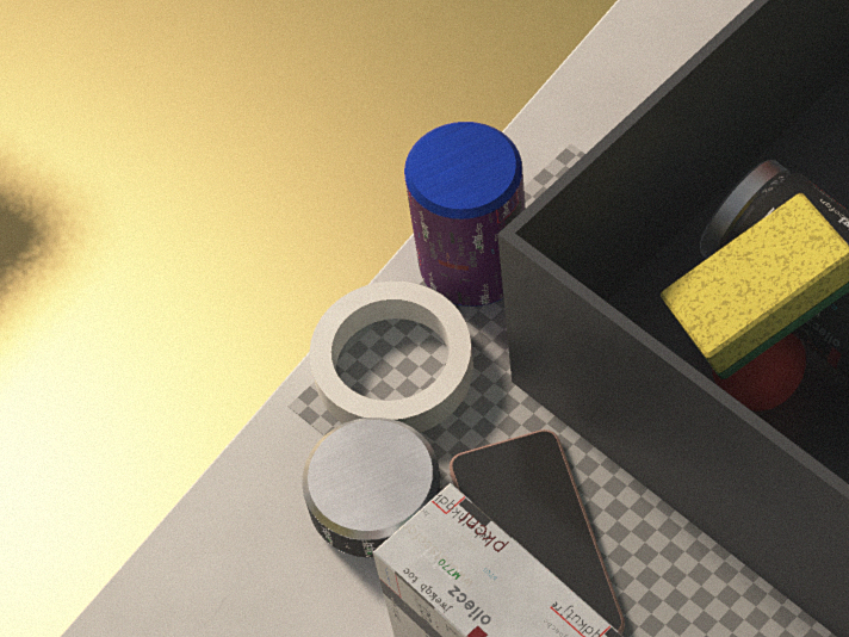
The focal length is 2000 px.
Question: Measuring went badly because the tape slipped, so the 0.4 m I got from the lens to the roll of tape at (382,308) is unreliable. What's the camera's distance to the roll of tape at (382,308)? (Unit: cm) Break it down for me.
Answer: Physical span ~ 10.6 cm
Edges: (310, 346), (472, 363)
Apparent span = sqrt((472 - 310)**2 + (363 - 346)**2) = 163 px
Distance from the camera = focal length * physical span / apparent span = 2000 * 10.6 / 163 = 130.1 cm
